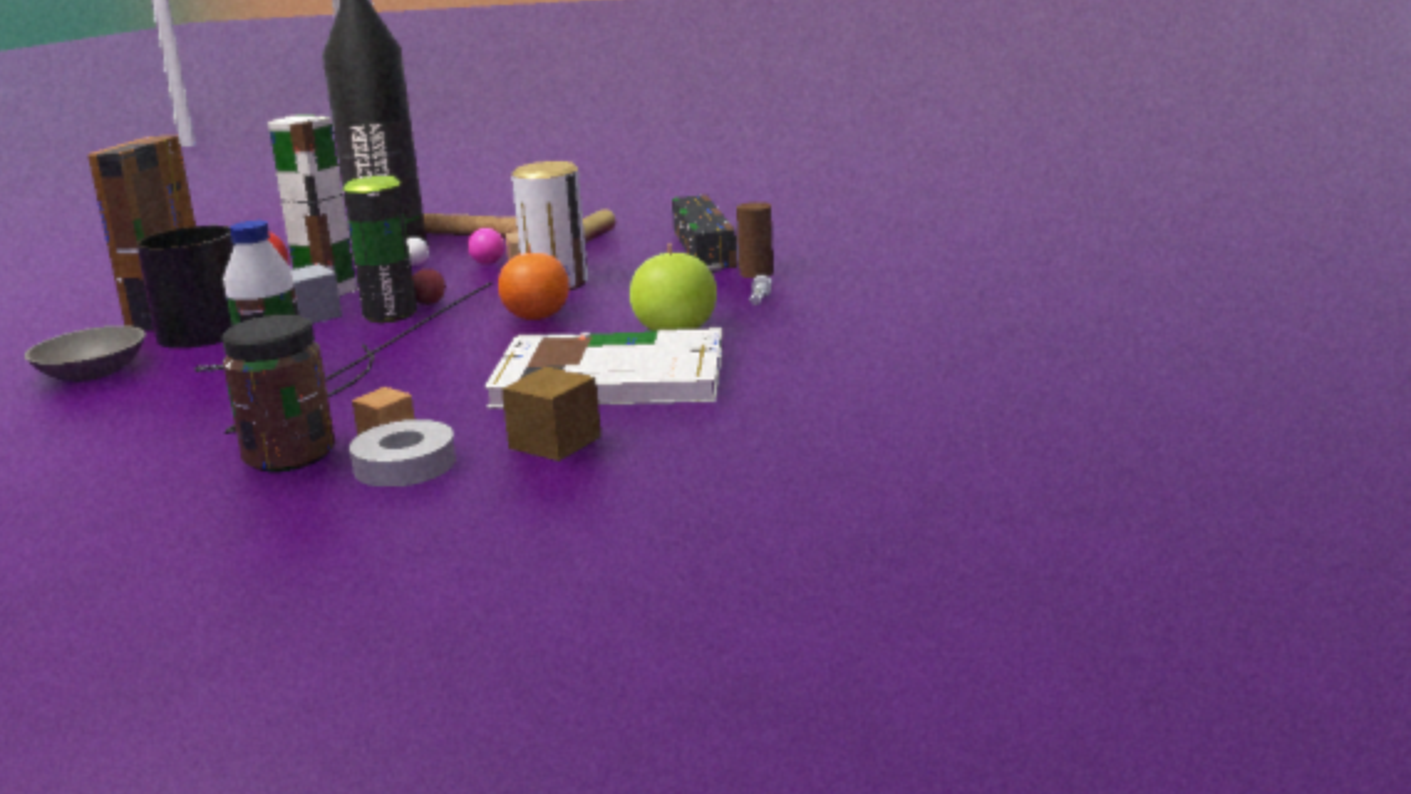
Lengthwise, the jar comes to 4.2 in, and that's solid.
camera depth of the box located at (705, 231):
50 in.
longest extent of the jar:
4.2 in.
